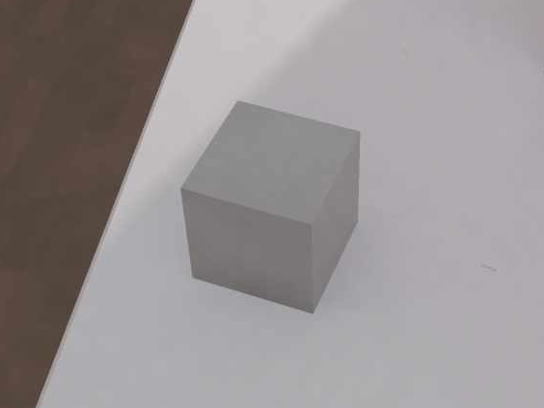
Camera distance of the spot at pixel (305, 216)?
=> I'd say 12.9 inches.
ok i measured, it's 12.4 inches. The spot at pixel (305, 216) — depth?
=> Depth: 12.4 inches.
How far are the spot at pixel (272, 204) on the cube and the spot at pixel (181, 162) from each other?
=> 3.1 inches
